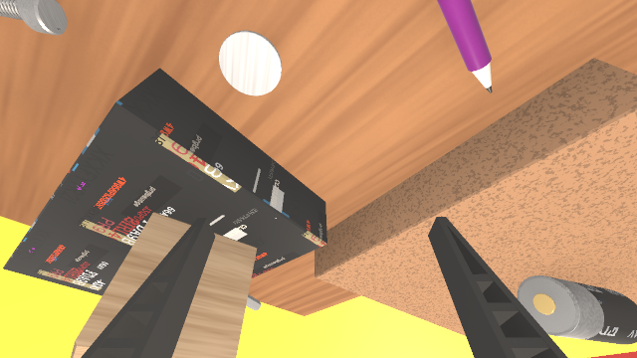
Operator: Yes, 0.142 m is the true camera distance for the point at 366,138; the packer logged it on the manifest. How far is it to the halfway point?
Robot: 0.071 m.
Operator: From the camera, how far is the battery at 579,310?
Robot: 0.157 m.
